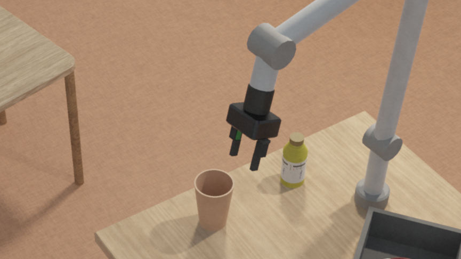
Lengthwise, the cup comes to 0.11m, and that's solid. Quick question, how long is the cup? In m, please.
0.11m.
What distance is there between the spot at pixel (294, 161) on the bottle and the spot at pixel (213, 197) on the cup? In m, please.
About 0.2m.
